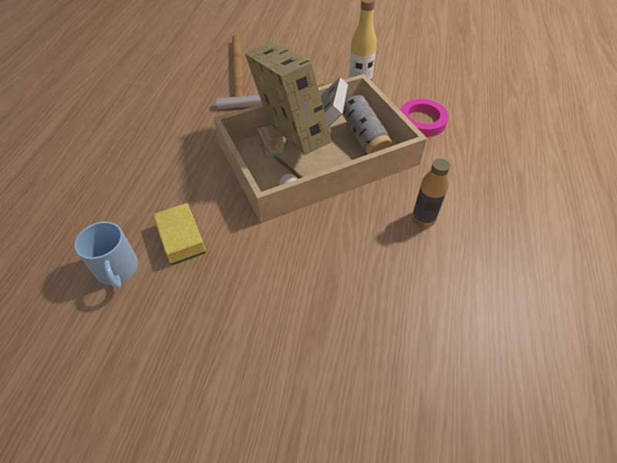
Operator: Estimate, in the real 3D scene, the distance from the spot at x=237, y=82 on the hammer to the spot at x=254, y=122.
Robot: 185 mm
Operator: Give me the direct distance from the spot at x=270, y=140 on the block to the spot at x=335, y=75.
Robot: 353 mm
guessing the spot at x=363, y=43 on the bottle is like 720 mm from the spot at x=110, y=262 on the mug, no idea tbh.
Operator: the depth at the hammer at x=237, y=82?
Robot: 1113 mm
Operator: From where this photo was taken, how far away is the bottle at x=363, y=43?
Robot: 1001 mm
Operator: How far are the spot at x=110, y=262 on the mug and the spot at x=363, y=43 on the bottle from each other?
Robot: 719 mm
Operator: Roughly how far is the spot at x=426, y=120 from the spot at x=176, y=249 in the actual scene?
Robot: 665 mm
